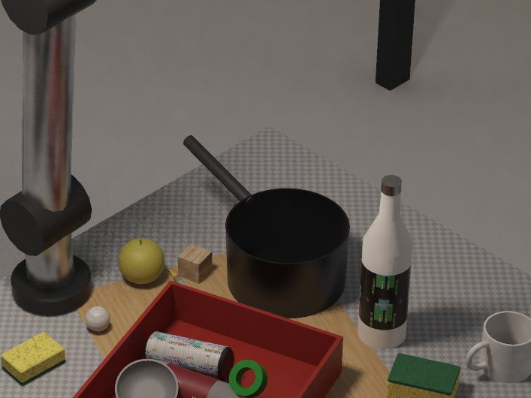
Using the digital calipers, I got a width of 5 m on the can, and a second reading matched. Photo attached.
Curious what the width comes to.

That 5 m doesn't fit this picture. I'd estimate 5 centimetres.

